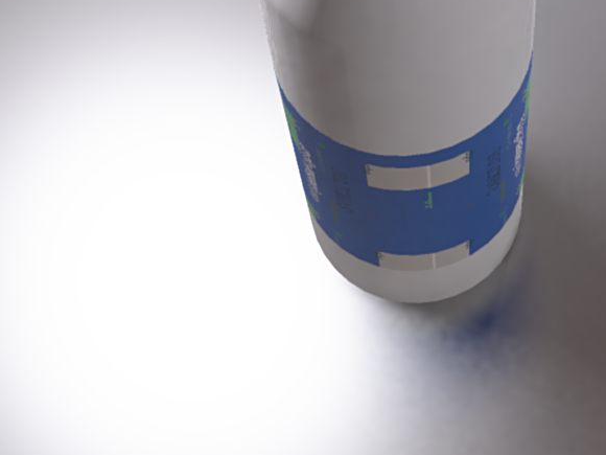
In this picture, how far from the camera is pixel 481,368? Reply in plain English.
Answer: Pixel 481,368 sits 70.5 centimeters from the camera.
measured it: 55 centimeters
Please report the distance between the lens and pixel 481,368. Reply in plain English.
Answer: The z-distance from the camera to pixel 481,368 is 55 centimeters.
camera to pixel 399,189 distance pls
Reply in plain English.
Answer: Seen from the camera, pixel 399,189 lies at a depth of 46.8 centimeters.
